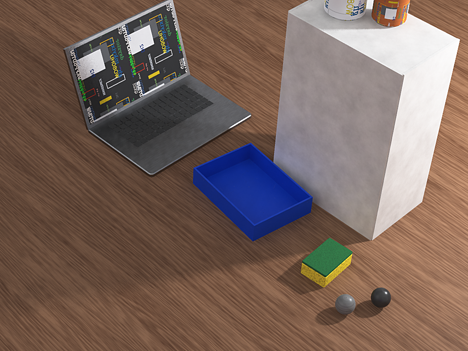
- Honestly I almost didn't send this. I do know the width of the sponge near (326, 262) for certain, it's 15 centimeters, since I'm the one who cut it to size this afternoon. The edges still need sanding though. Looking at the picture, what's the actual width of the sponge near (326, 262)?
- 15 centimeters.
